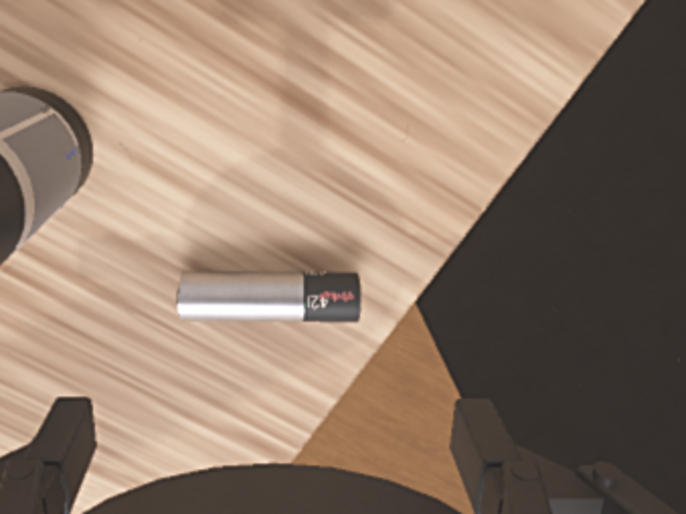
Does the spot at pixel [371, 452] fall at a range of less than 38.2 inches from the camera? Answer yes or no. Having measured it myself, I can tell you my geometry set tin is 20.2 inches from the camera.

no

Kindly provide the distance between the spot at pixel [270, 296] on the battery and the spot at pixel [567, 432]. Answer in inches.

About 20.7 inches apart.

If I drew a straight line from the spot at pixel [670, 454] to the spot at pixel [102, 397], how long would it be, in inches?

~19.1 inches

